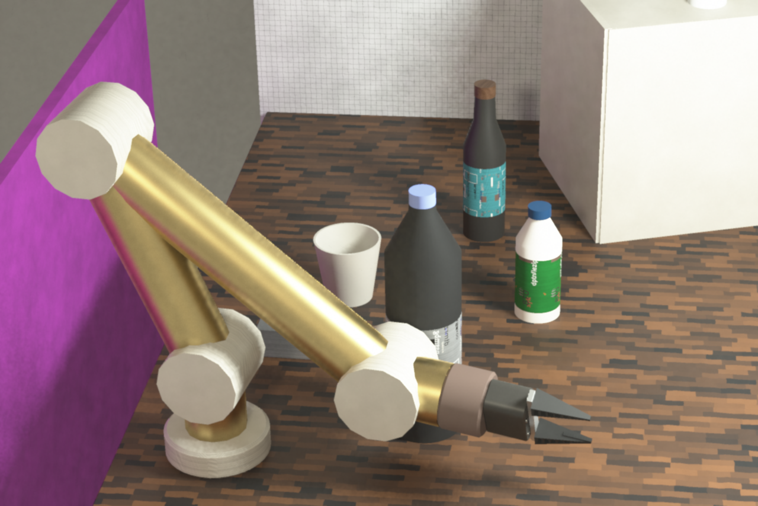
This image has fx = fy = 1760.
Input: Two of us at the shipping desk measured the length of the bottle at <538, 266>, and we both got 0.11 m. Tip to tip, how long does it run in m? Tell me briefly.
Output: Based on your figure, 0.11 m.
